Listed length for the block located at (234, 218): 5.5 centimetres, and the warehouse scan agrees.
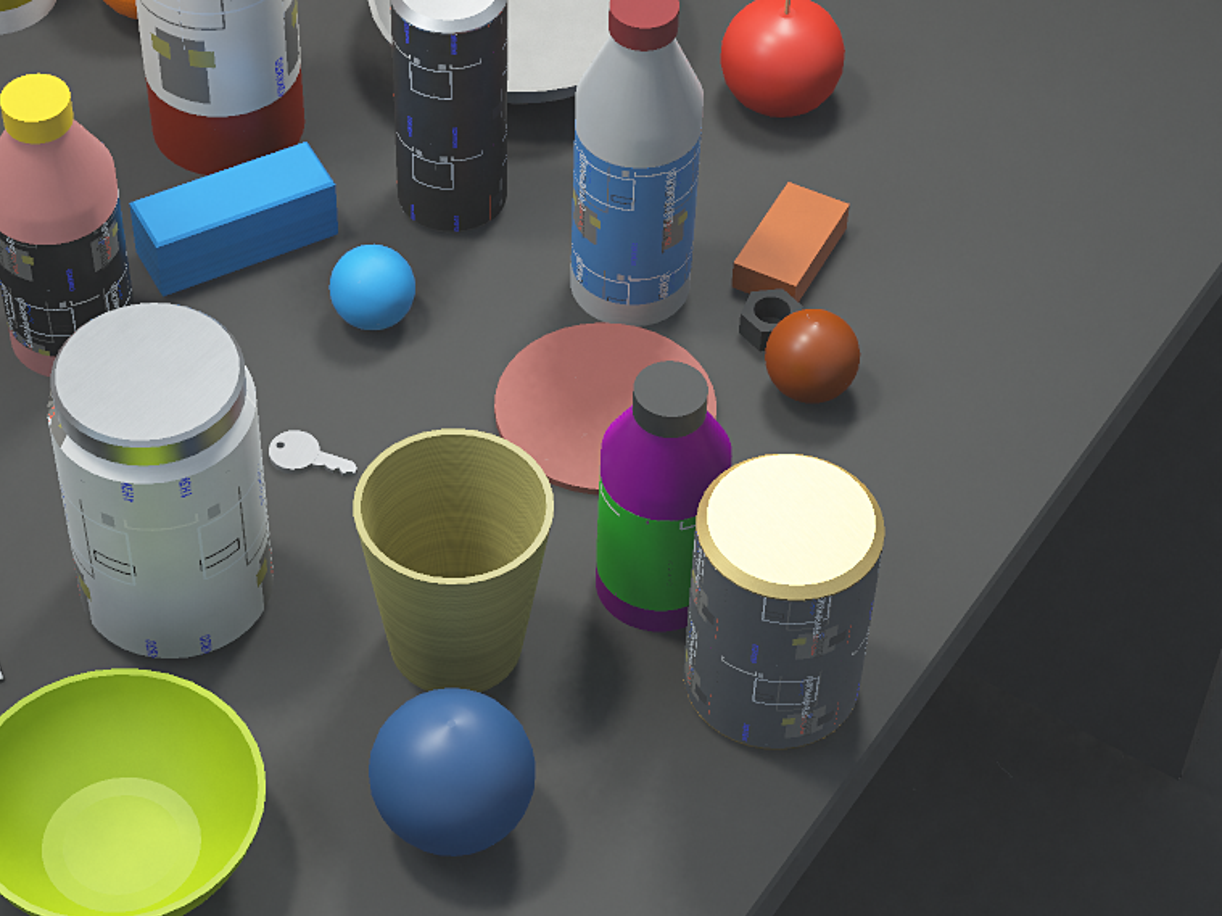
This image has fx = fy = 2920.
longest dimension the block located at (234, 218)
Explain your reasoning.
True span ≈ 5.5 cm (from the question)
Answer: 5.5 cm
